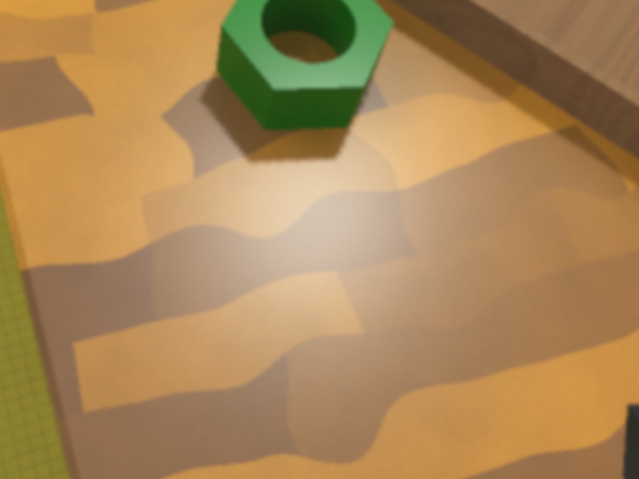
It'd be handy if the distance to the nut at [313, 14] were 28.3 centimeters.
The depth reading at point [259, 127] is 24.6 centimeters.
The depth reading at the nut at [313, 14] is 25.3 centimeters.
